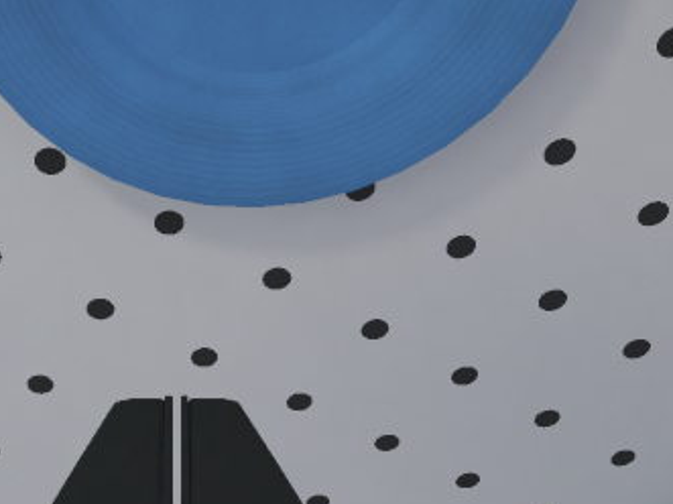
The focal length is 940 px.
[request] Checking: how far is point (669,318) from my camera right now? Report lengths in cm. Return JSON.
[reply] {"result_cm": 31.3}
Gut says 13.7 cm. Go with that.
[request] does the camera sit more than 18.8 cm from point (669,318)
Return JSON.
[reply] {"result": true}
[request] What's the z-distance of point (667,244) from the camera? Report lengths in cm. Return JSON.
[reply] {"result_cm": 29.4}
